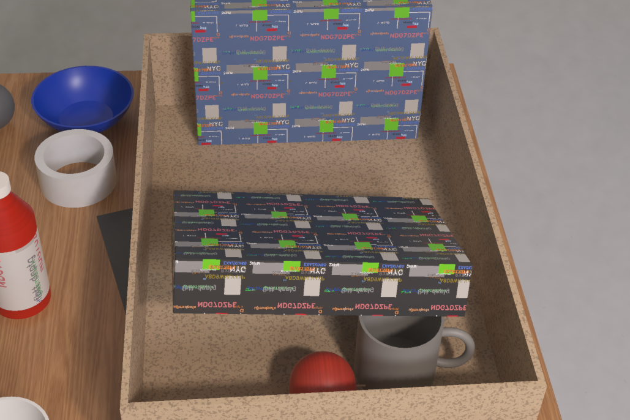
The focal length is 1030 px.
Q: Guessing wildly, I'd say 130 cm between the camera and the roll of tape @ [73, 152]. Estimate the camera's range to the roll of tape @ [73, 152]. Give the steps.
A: Real size ≈ 9.5 cm
Endpoints: (37, 173), (114, 162)
Size in the image = √((114 − 37)² + (173 − 162)²) = 78 px
Distance = focal length × real size / size in the image = 1030 × 9.5 / 78 = 125.4 cm
